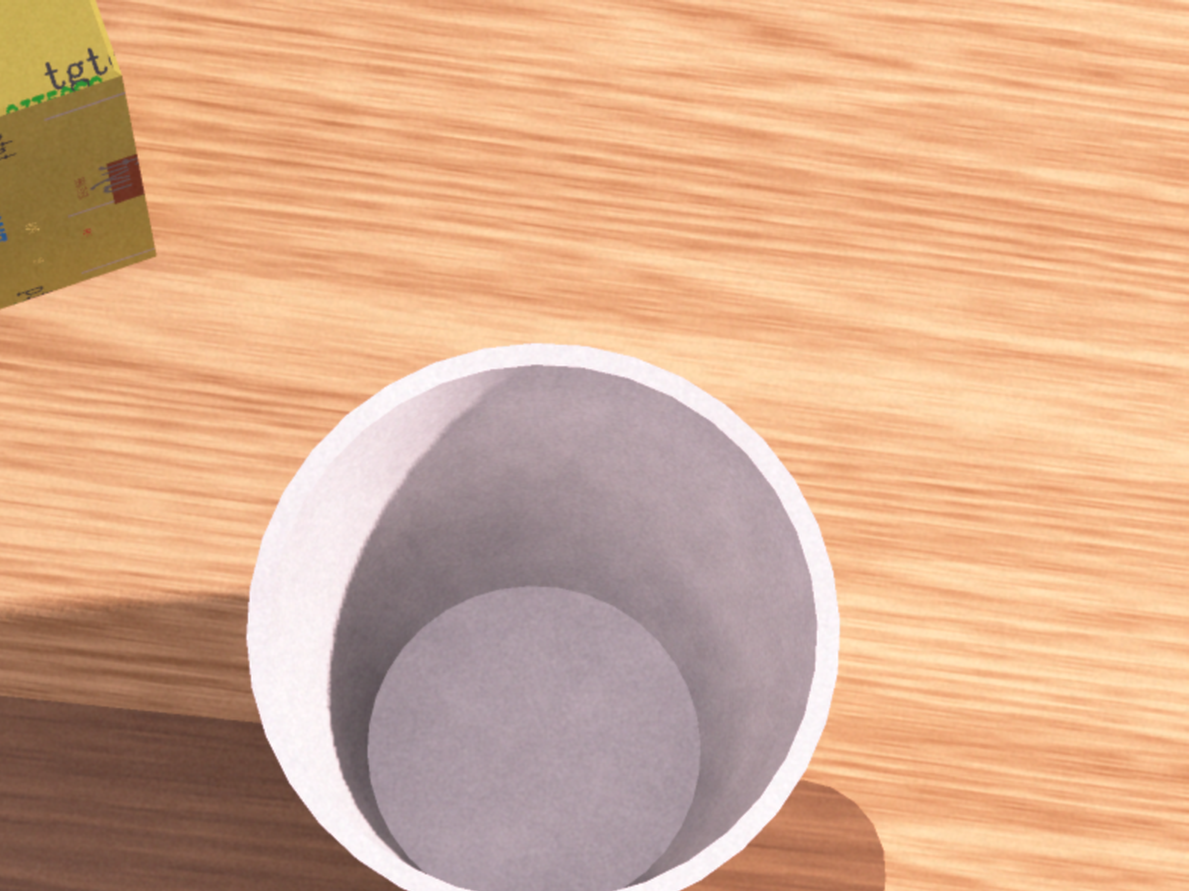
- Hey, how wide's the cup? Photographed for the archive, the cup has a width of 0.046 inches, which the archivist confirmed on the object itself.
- 0.046 inches can't be right. It looks like about 3.1 inches.
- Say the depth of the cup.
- Maybe 32.7 inches.
